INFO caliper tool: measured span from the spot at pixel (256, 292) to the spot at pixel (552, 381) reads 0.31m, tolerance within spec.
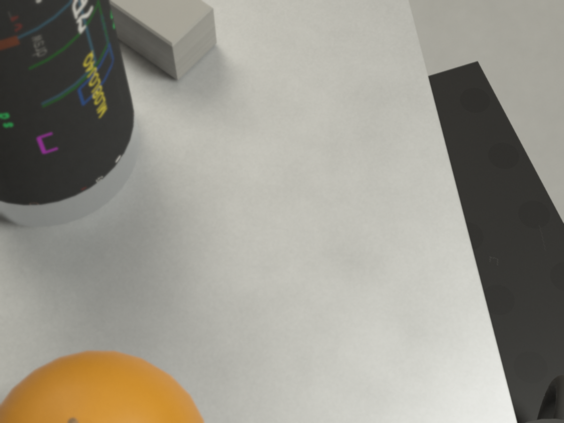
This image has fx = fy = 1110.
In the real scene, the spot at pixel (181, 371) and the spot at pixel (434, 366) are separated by 0.089m, point to point.
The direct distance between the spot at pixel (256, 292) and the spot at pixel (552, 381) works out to 0.31m.
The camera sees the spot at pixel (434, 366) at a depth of 0.394m.
